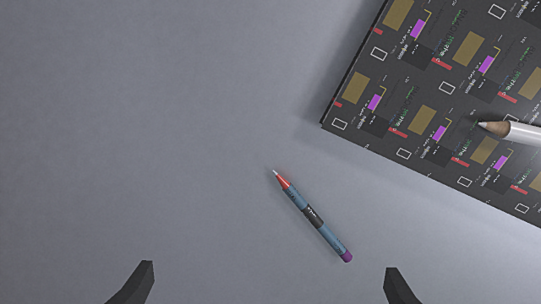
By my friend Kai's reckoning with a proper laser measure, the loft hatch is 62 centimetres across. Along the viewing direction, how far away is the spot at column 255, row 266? 31.4 centimetres
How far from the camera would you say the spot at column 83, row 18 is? 24 centimetres
